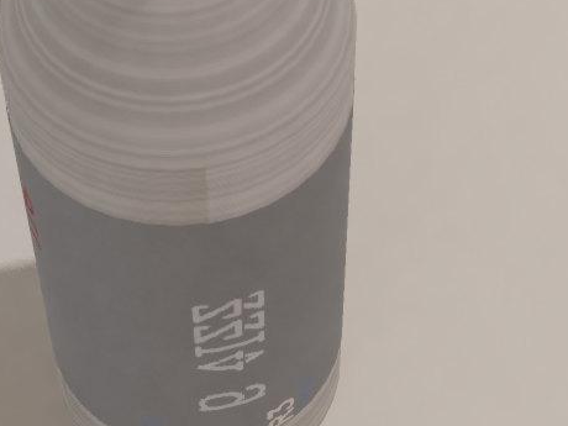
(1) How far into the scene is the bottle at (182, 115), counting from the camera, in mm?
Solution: 275 mm
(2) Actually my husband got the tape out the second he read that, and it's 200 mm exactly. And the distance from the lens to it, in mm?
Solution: 200 mm
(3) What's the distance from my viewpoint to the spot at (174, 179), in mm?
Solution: 205 mm
